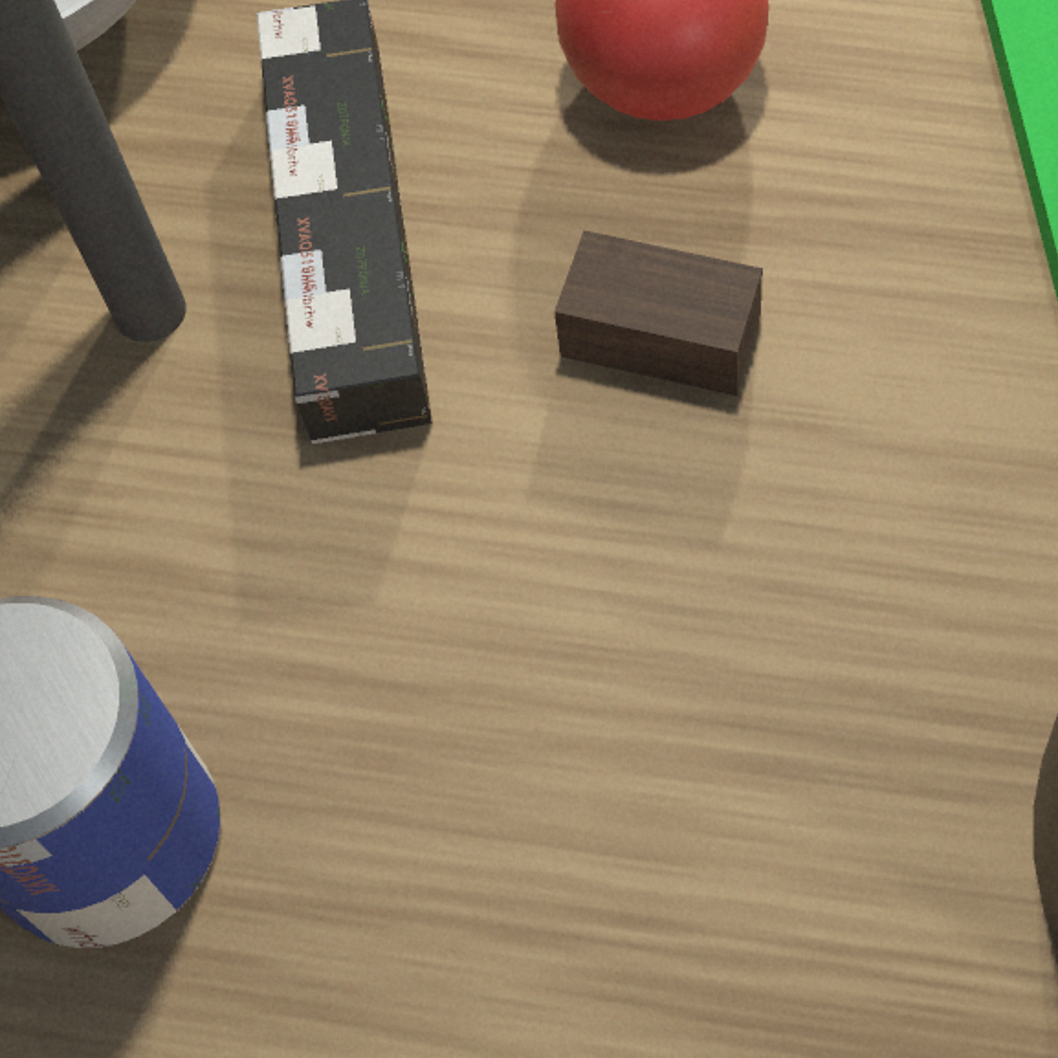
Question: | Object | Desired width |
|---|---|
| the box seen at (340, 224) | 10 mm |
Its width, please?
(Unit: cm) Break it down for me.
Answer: Distance ≈ 69.7 cm
Endpoints: (278, 228), (400, 211)
Size in the image = √((400 - 278)² + (228 - 211)²) = 123 px
Focal length ≈ 1900 px
Physical size = distance × size in the image / focal length = 69.7 × 123 / 1900 = 4.5 cm
